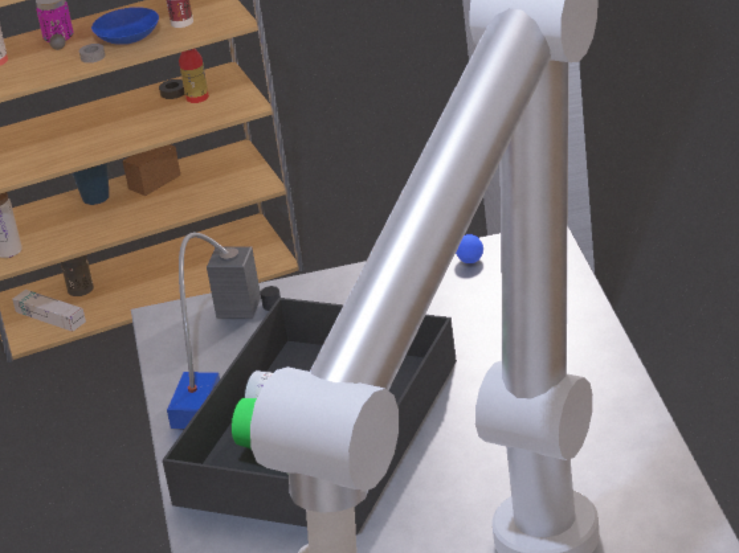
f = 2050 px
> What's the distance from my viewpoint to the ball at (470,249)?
3.03 m
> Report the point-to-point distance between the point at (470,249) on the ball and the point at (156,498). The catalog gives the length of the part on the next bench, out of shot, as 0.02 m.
1.29 m
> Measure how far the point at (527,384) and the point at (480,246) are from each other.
0.71 m
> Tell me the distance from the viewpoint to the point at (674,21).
5.57 m
